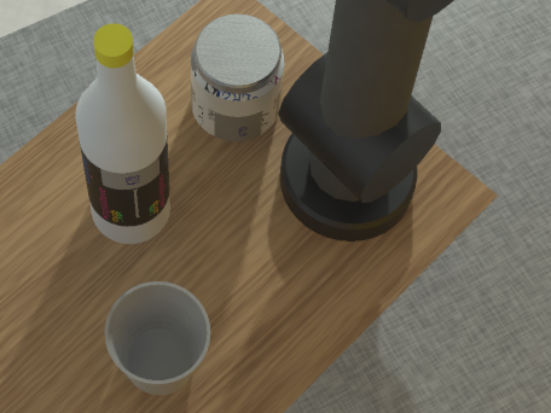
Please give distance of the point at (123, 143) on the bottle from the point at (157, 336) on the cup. 21.6 centimetres
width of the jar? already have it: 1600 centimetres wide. It looks closer to 8.4 centimetres, so I'd double-check that 1600 centimetres.
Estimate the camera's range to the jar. 116.8 centimetres
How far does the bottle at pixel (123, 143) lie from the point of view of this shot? 103.6 centimetres
